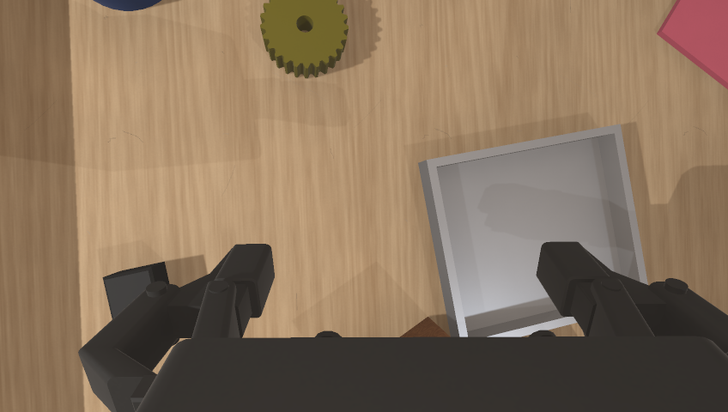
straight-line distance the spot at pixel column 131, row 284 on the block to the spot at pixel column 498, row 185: 193 millimeters.
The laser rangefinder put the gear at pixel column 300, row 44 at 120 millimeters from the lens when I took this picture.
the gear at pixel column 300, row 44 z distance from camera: 120 millimeters.
